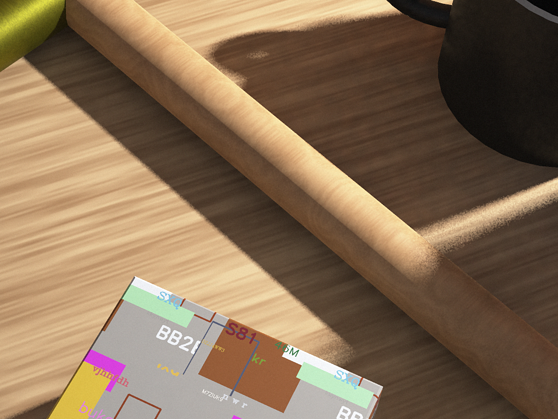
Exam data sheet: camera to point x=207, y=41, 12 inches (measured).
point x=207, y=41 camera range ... 12 inches
